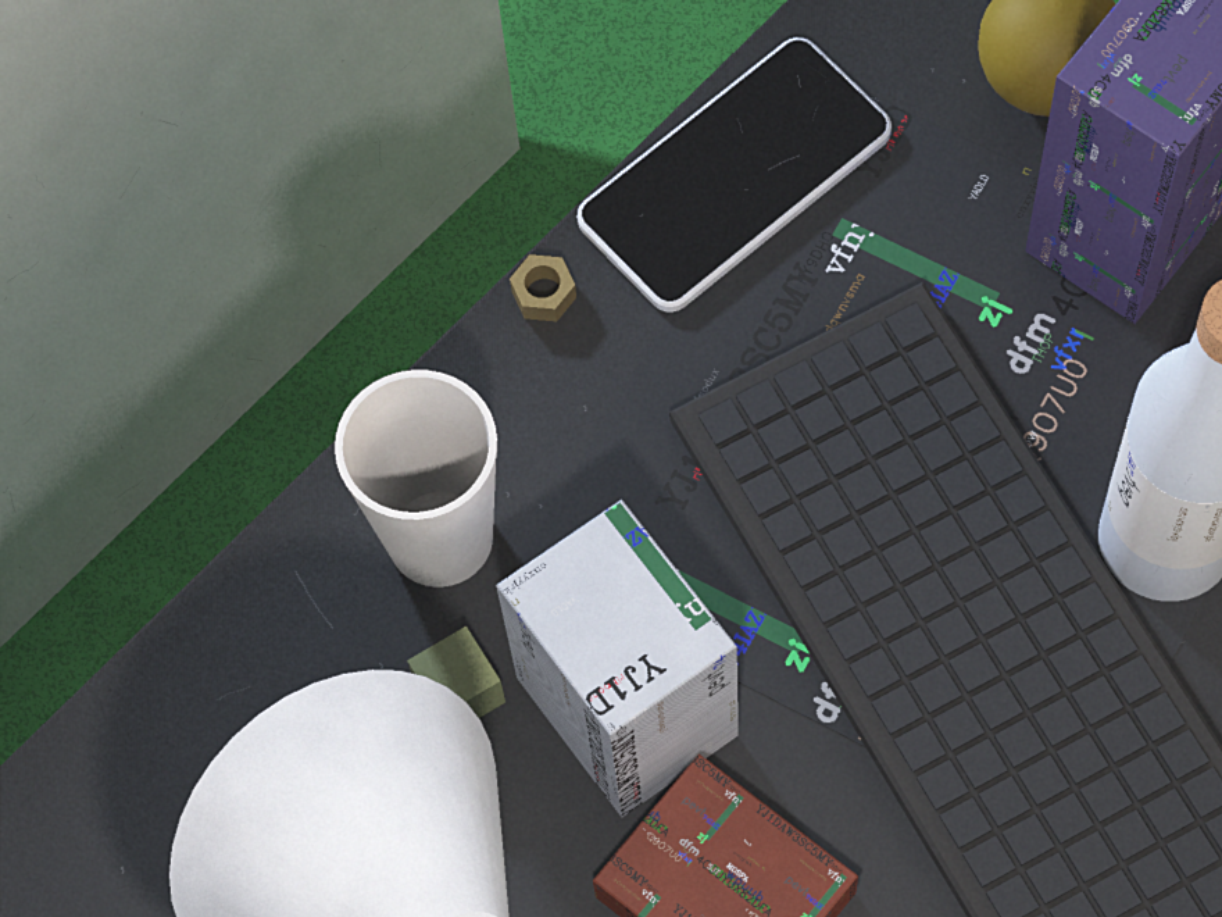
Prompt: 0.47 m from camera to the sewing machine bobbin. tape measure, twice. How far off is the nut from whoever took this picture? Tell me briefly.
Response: Roughly 1.42 m from the viewpoint.

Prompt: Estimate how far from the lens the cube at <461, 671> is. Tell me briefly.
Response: Looks like 1.33 m.

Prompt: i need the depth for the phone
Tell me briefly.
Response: It's roughly 1.44 m from the lens.

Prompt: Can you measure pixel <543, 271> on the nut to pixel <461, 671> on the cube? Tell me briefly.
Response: I get 0.2 m.

